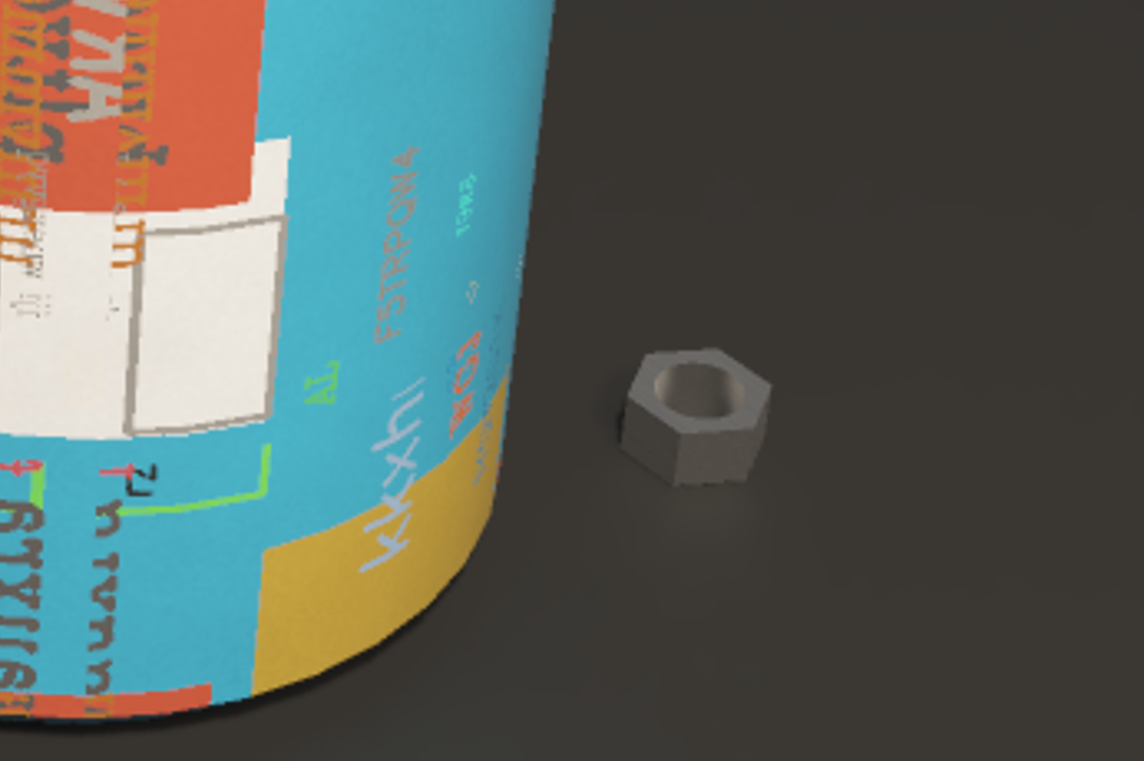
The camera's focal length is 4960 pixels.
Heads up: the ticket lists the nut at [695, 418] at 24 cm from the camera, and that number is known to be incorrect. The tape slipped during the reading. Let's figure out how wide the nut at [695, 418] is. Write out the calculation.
Distance ≈ 48.6 cm
Edges: (626, 416), (765, 416)
Apparent size = 765 - 626 = 139 px
Physical size = distance * apparent size / focal length = 48.6 * 139 / 4960 = 1.4 cm
